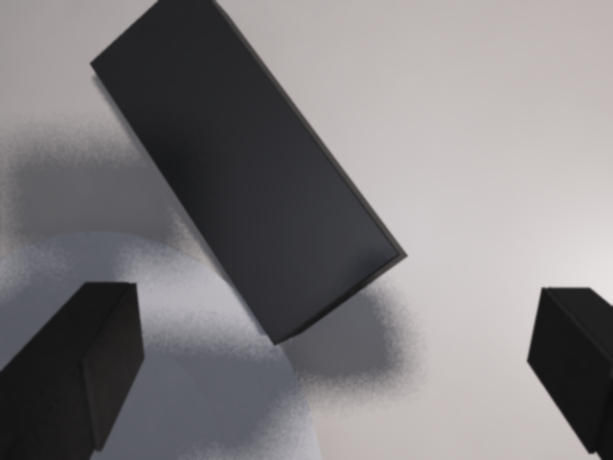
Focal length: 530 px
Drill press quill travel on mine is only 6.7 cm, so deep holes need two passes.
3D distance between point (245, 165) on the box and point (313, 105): 6.2 cm
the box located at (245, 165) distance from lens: 23.3 cm
